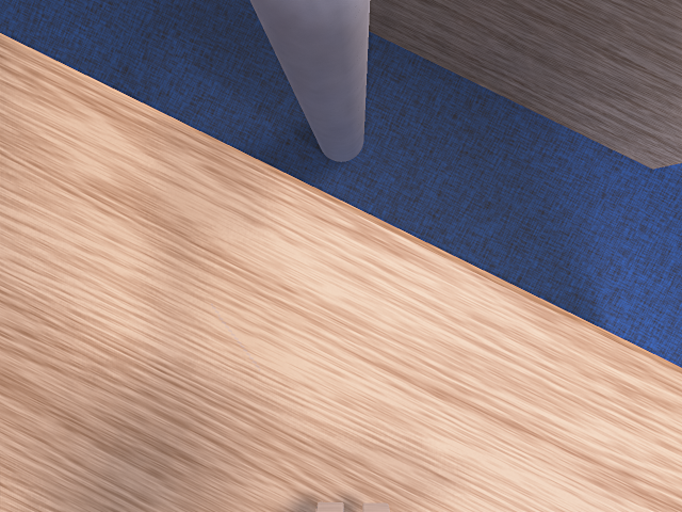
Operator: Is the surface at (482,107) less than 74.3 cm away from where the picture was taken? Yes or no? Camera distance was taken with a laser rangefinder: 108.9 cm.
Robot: no
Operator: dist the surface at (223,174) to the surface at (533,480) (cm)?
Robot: 16.5 cm
